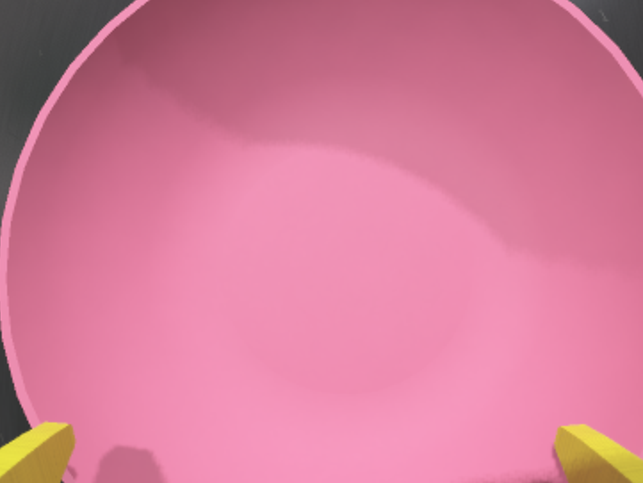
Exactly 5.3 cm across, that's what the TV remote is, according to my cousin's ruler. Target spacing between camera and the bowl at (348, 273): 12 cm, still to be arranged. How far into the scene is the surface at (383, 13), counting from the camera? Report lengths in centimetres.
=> about 13.5 cm
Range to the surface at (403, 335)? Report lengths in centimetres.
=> about 13.6 cm
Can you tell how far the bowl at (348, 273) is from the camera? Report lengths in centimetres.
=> about 14.1 cm
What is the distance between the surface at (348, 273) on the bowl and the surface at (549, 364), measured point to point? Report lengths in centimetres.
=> about 5.7 cm
